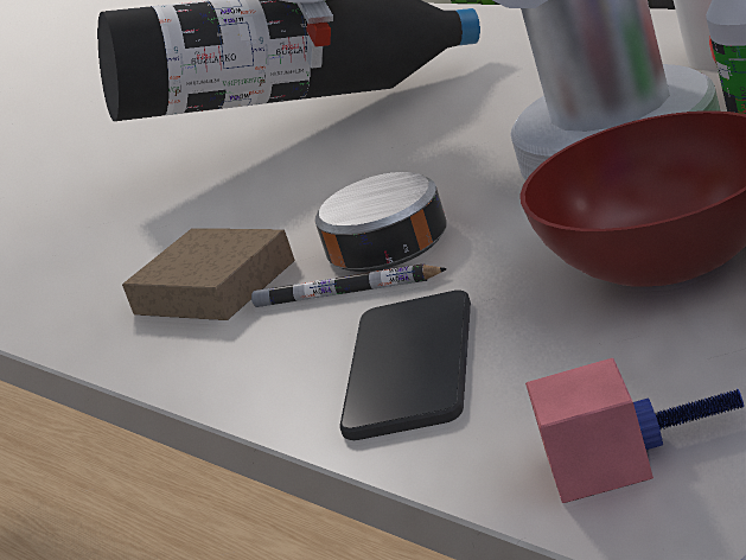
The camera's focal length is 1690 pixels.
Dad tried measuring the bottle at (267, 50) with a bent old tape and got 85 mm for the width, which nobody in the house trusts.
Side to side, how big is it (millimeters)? 79
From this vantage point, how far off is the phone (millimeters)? 965
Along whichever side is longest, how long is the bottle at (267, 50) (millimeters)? 316
